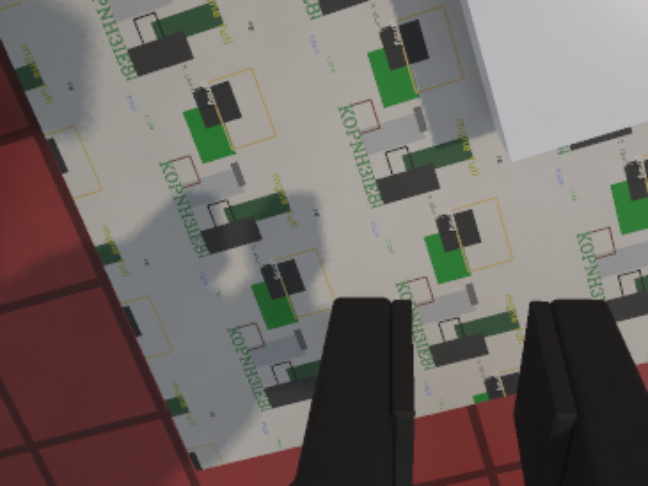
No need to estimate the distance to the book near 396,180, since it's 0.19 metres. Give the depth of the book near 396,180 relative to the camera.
0.19 metres

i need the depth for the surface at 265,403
approx. 0.215 metres

